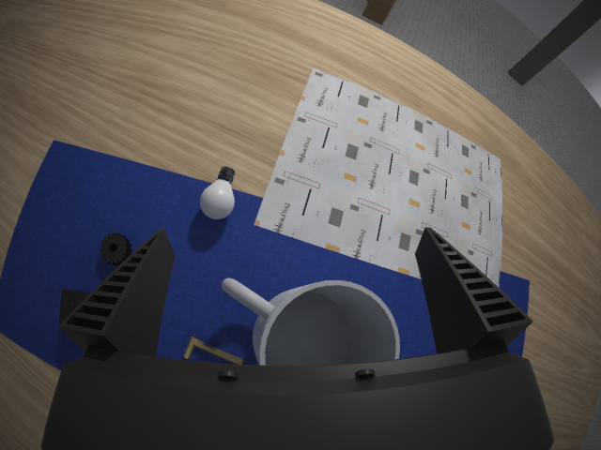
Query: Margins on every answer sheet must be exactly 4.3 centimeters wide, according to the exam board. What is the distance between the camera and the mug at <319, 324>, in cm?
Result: 24.4 cm.
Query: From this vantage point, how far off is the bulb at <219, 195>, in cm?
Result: 22.9 cm.
